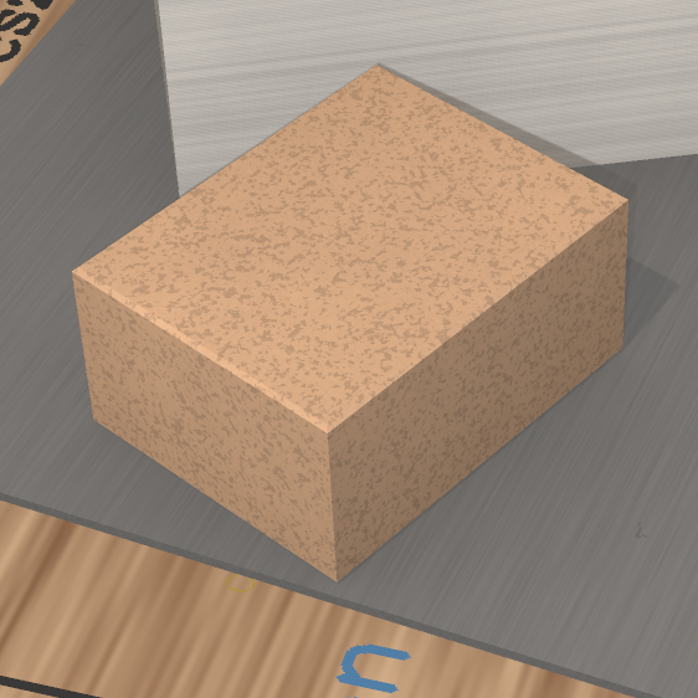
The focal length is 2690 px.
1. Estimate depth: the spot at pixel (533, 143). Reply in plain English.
About 49 cm from the camera.
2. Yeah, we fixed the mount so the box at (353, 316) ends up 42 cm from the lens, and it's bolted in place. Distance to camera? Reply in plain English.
It's 42 cm, as stated.
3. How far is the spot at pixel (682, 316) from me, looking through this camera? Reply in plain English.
47 cm from the camera.
